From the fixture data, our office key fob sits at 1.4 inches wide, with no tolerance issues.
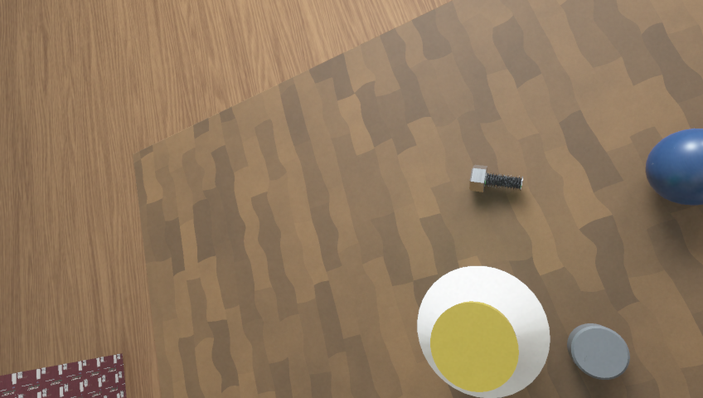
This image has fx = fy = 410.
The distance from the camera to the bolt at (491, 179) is 12 inches.
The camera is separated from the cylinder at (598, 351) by 10 inches.
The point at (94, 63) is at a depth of 75 inches.
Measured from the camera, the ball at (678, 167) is 10 inches away.
